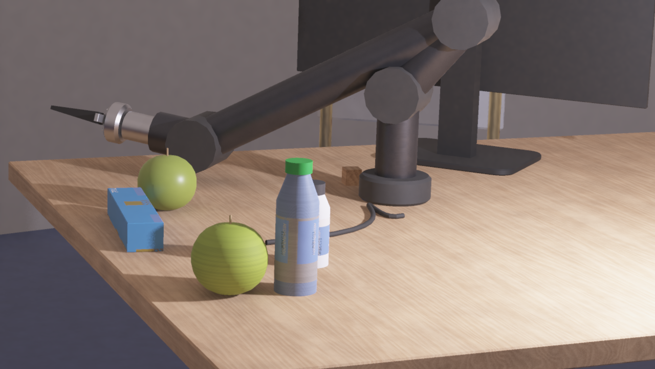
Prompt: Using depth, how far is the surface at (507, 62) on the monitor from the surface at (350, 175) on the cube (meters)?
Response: 0.33

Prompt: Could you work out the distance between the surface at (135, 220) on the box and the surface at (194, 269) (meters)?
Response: 0.21

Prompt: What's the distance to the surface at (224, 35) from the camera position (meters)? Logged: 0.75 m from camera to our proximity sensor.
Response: 5.6

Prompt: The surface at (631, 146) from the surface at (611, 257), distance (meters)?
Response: 0.73

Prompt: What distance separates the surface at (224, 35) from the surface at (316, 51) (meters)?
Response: 2.97

